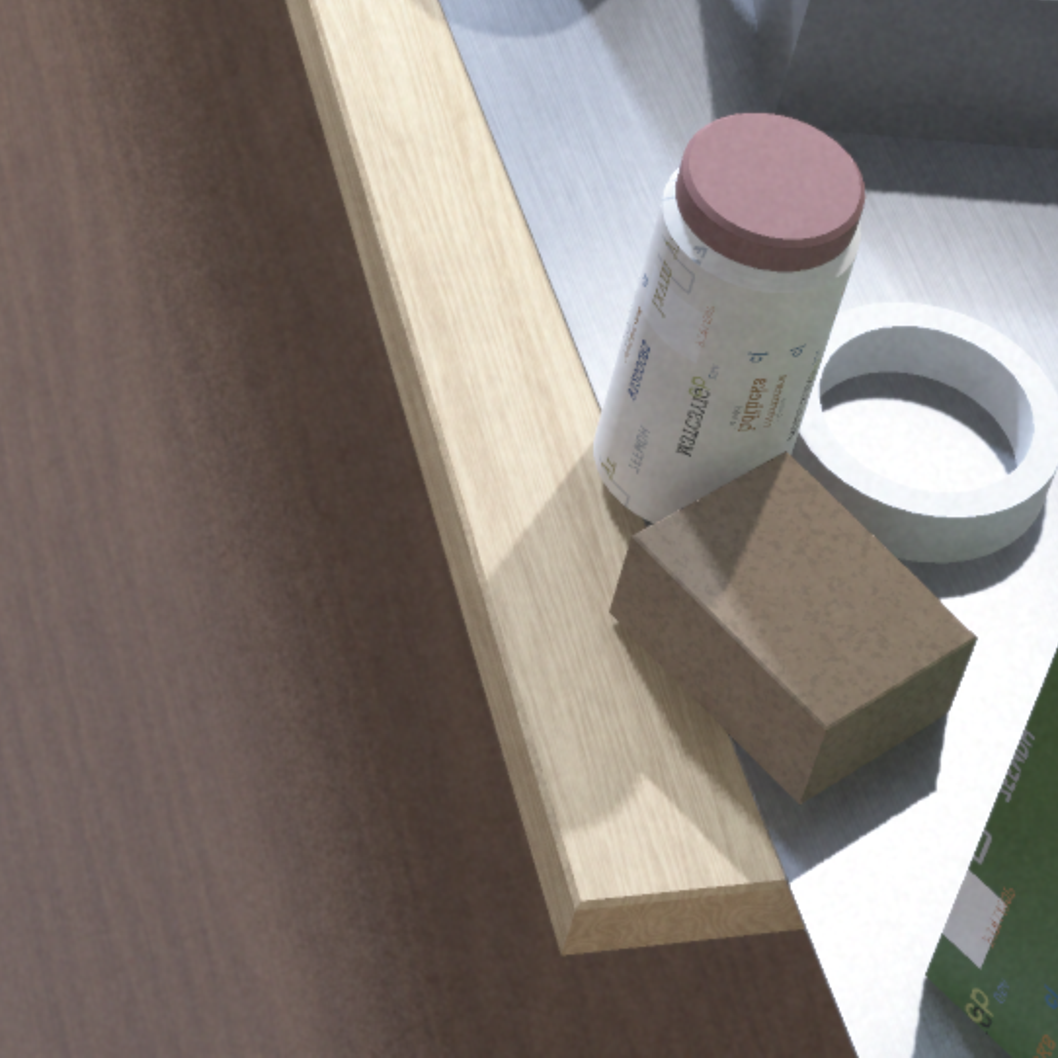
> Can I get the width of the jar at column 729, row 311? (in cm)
6 cm.
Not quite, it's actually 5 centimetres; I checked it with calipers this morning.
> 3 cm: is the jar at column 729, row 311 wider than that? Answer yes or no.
Yes.
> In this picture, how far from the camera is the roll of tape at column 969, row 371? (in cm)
131 cm.
